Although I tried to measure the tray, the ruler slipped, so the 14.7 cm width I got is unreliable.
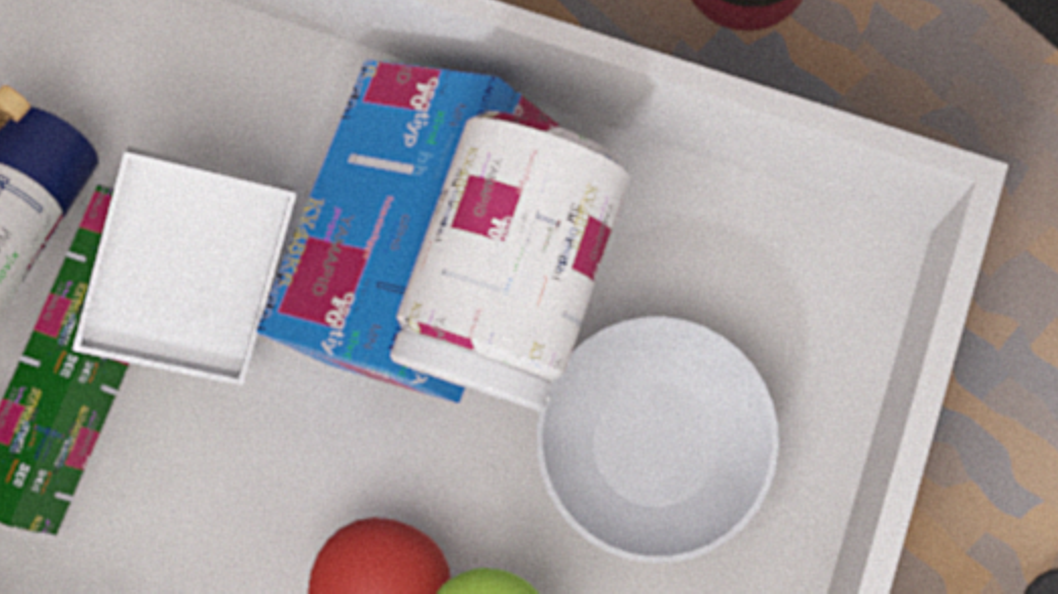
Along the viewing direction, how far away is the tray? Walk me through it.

True span ≈ 8.8 cm
Edge pixels: (102, 246), (267, 289)
Span in pixels = sqrt((267 - 102)^2 + (289 - 246)^2) = 171 px
Focal length ≈ 1600 px
Depth = focal length * true span / span in pixels = 1600 * 8.8 / 171 = 82.3 cm
